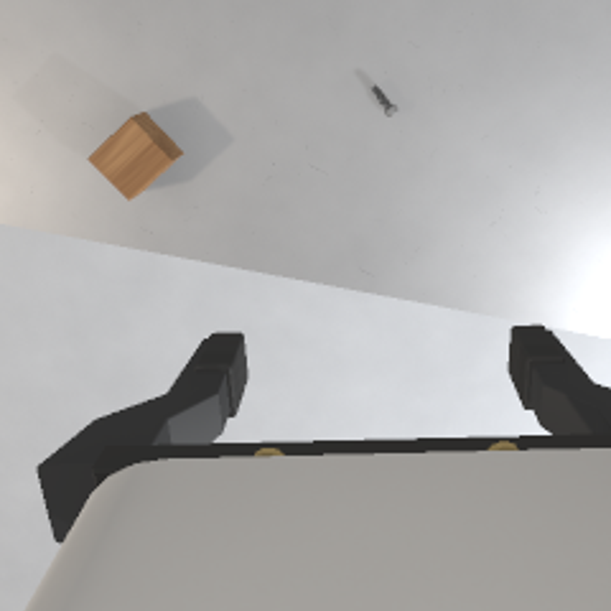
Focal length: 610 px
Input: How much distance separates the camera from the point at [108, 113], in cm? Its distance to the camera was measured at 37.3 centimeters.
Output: The camera is 37.3 centimeters from the point at [108, 113].
